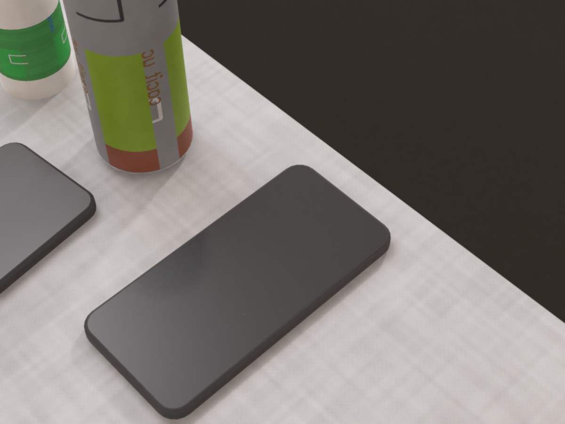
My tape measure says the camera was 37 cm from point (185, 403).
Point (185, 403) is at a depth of 37 cm.
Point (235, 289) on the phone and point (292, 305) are 2.3 cm apart.
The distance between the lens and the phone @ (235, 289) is 39.9 cm.
